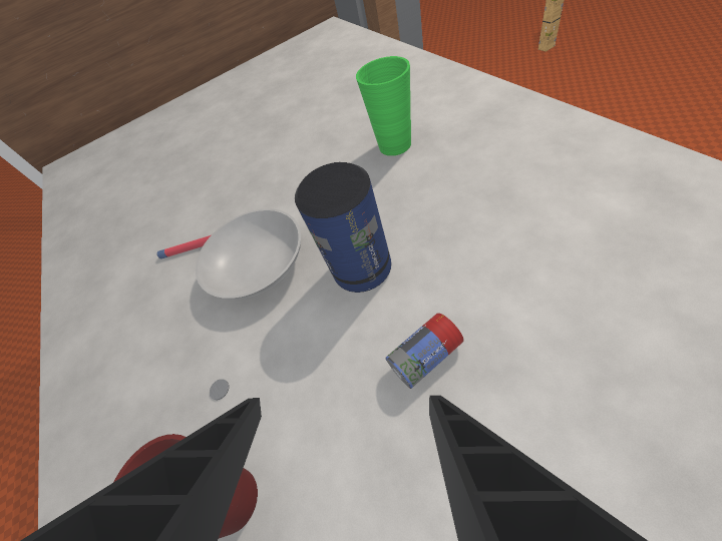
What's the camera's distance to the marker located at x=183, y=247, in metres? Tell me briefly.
The marker located at x=183, y=247 sits about 0.46 m away.
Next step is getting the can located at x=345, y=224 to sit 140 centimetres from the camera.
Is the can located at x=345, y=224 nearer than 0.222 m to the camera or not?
No.
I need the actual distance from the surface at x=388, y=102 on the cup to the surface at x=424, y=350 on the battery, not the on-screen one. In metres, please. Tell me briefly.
Roughly 0.298 m in a straight line.
